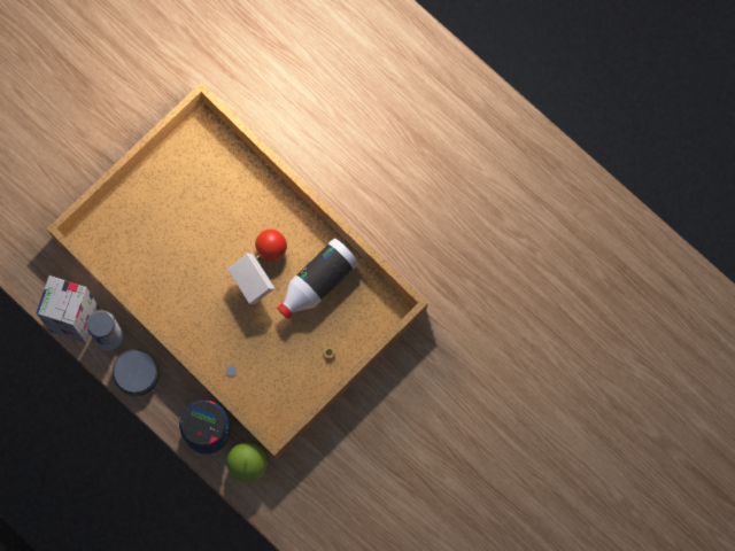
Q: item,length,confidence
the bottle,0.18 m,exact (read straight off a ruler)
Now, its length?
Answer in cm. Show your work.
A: Actual size ≈ 18.0 cm (from the question)
No estimate is needed, so the answer is 18.0 cm.
